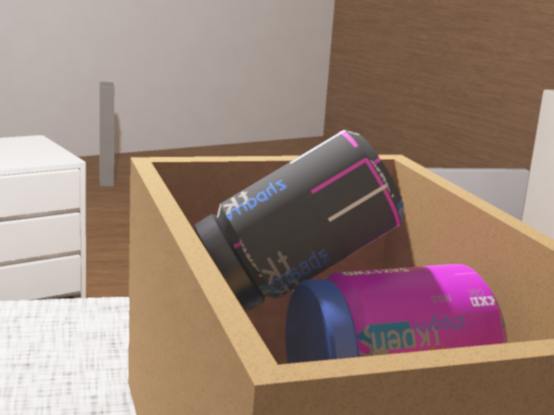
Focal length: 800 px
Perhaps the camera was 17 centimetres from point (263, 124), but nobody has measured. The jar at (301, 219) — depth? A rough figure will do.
42 centimetres

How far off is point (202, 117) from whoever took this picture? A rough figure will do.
415 centimetres

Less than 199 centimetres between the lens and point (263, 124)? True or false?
False

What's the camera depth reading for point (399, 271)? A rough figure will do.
43 centimetres

